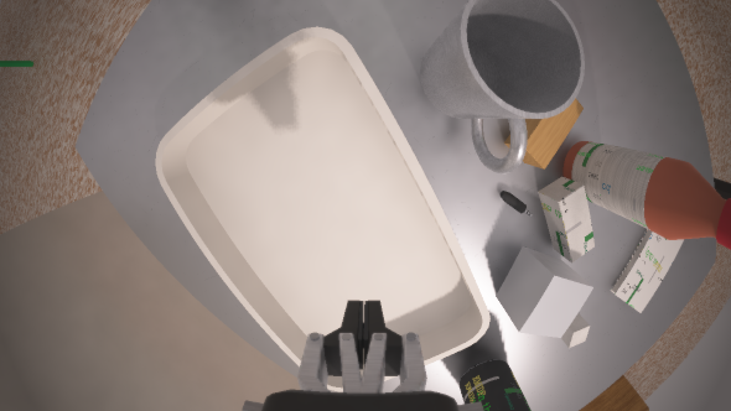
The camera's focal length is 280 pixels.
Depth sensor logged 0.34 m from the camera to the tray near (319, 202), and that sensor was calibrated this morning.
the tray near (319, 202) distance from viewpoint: 0.34 m
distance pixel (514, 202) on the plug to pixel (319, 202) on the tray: 0.244 m
